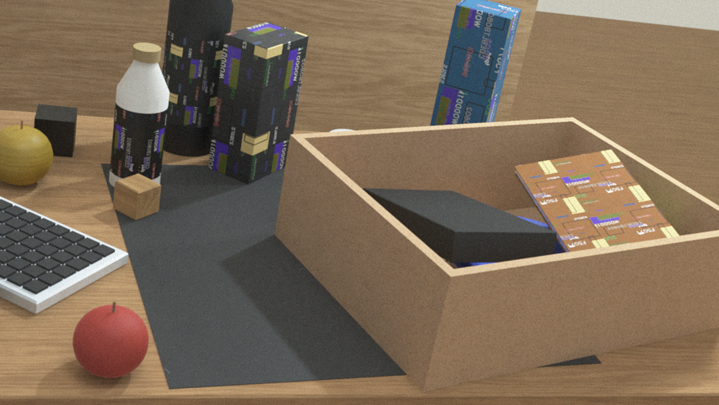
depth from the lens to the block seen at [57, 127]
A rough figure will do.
127 cm.
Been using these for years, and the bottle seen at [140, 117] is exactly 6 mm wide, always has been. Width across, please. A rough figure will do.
Roughly 6 cm. The 6 mm figure must have the wrong number or unit.
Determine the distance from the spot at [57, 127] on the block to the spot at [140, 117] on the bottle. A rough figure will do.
13 cm.
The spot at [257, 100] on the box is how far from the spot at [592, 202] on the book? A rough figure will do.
40 cm.
